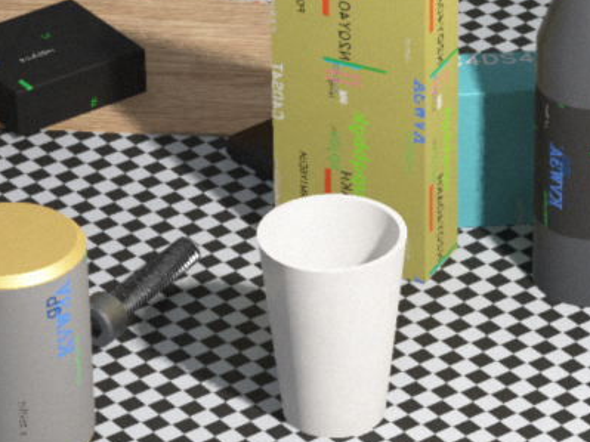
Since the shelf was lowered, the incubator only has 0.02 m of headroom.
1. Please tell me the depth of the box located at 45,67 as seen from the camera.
2.2 m
